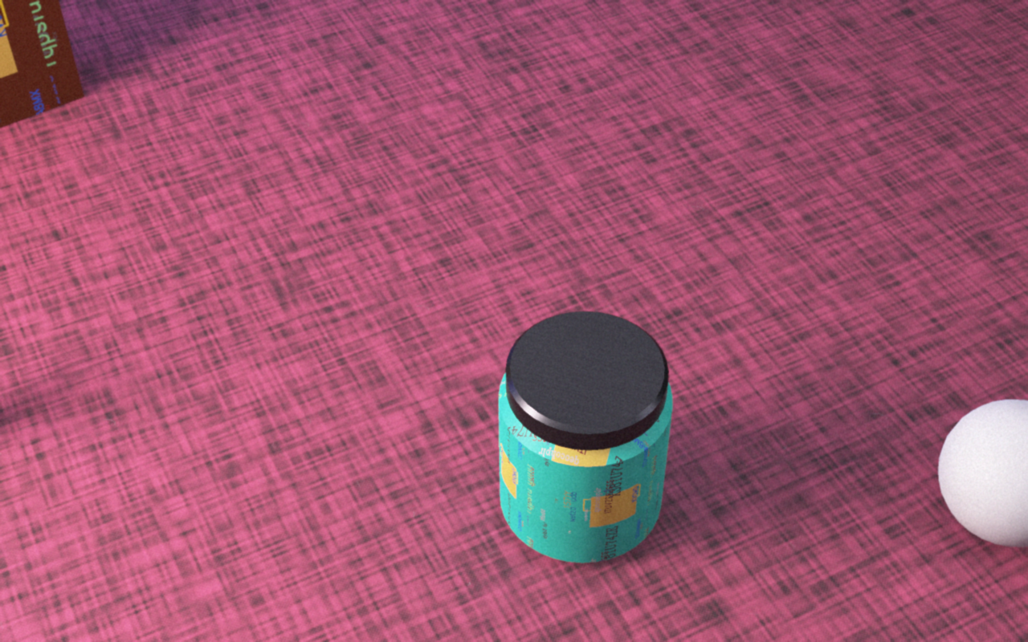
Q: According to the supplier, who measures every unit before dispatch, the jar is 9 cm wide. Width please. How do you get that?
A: True size = 9.0 cm (given)
So the width is 9.0 cm.
